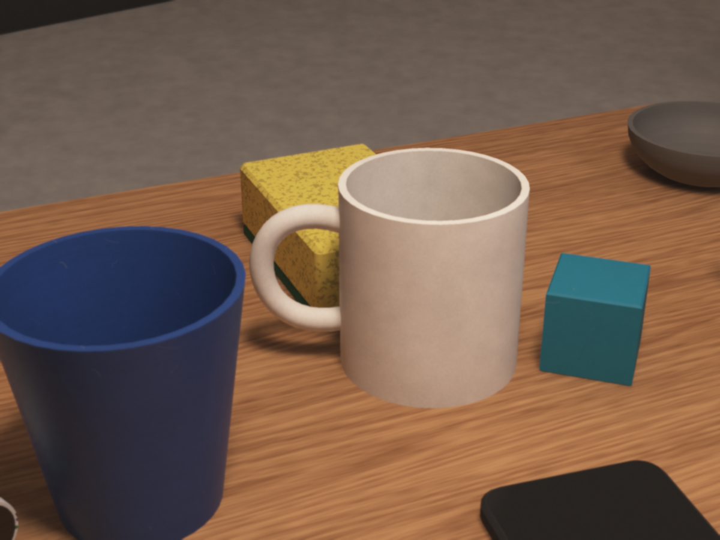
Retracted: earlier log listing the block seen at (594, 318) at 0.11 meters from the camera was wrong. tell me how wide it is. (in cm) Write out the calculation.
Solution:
Distance from the camera ≈ 44.3 cm
Edge pixels: (544, 312), (642, 325)
Apparent size = √((642 − 544)² + (325 − 312)²) = 99 px
Focal length ≈ 1100 px
True size = distance from the camera × apparent size ÷ focal length = 44.3 × 99 ÷ 1100 = 4.0 cm
